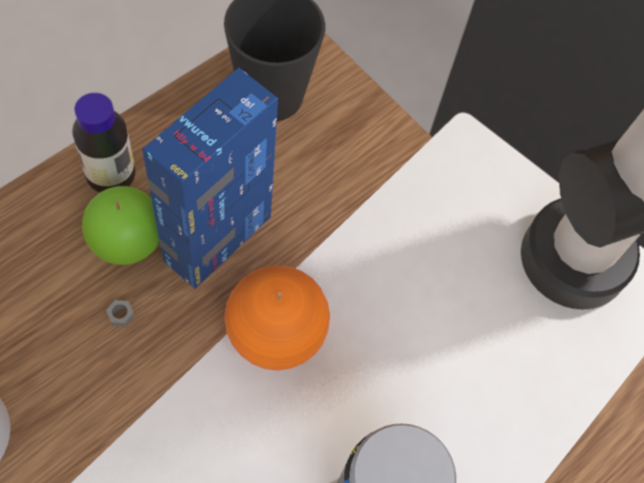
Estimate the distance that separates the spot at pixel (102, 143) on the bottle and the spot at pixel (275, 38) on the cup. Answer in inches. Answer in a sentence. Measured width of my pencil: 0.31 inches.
The direct distance between the spot at pixel (102, 143) on the bottle and the spot at pixel (275, 38) on the cup works out to 7.8 inches.
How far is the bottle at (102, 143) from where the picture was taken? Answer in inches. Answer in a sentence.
The camera depth at the bottle at (102, 143) is 28.7 inches.
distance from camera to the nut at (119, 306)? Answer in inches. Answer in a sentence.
The camera is separated from the nut at (119, 306) by 29.3 inches.
